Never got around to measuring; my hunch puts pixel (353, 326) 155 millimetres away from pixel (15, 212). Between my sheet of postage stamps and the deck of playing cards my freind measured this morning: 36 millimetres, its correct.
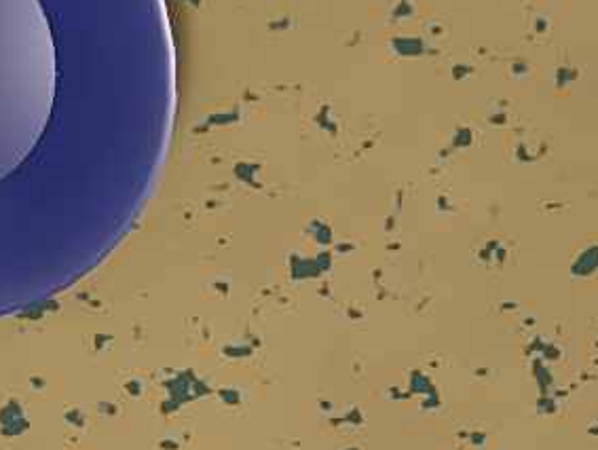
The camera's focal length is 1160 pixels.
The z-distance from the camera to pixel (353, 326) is 328 millimetres.
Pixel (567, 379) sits 336 millimetres from the camera.
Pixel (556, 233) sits 316 millimetres from the camera.
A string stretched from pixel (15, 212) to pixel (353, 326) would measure 99 millimetres.
